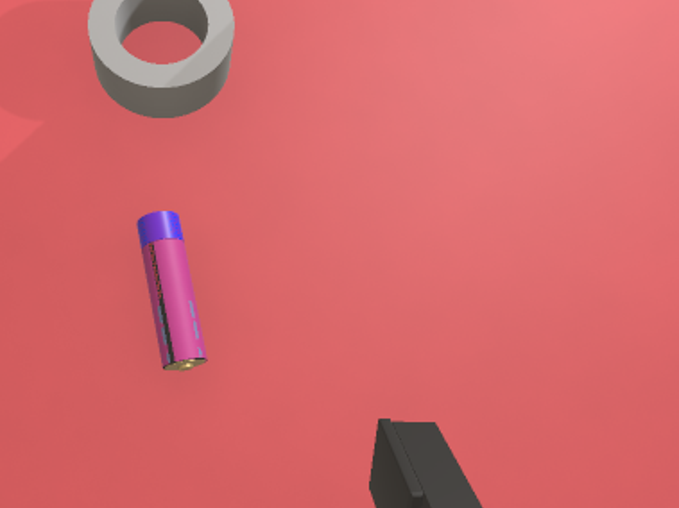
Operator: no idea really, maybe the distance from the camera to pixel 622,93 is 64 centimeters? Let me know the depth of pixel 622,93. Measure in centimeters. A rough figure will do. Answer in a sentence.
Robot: It's about 29 centimeters away.
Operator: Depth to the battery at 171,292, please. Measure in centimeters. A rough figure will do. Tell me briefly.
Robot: 21 centimeters.
